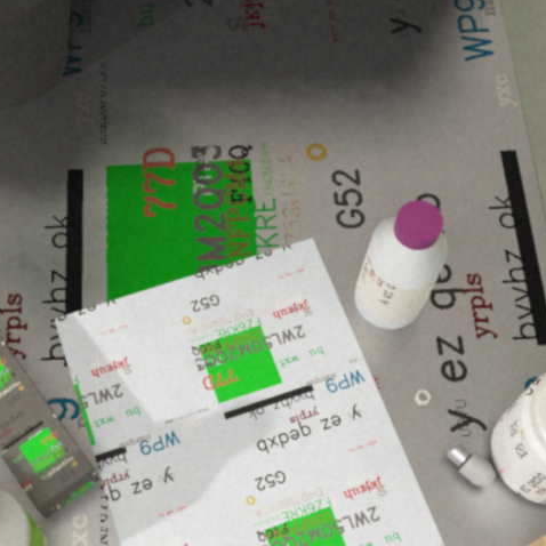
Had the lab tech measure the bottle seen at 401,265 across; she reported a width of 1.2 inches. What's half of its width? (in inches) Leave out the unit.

0.6

